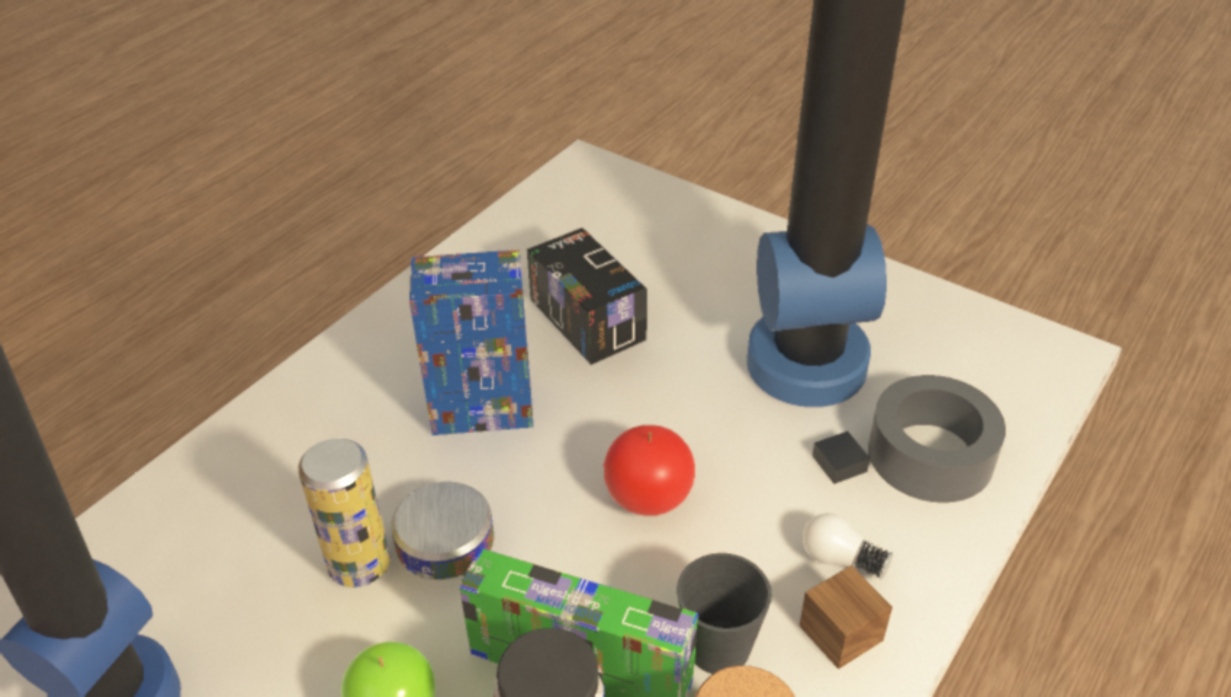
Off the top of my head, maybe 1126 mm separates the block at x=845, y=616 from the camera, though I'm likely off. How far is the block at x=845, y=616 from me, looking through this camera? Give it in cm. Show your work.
Actual span ≈ 6.5 cm
Edge pixels: (814, 643), (875, 589)
Apparent span = √((875 − 814)² + (643 − 589)²) = 81 px
Focal length ≈ 1140 px
Distance from the camera = focal length × actual span ÷ apparent span = 1140 × 6.5 ÷ 81 = 91.5 cm
